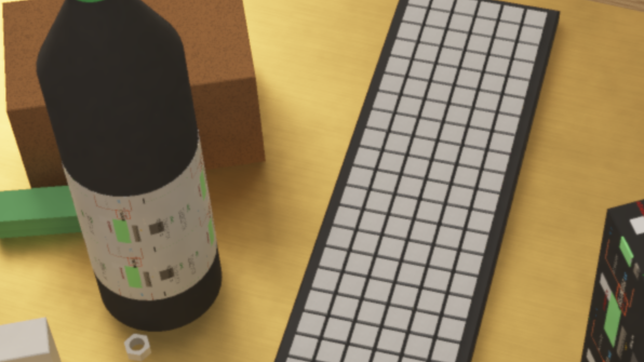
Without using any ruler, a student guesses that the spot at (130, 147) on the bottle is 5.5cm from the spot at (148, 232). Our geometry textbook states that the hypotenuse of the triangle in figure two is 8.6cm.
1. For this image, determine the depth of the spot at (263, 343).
Seen from the camera, the spot at (263, 343) lies at a depth of 106.8cm.
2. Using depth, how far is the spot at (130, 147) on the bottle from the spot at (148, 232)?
A string stretched from the spot at (130, 147) on the bottle to the spot at (148, 232) would measure 8.6cm.
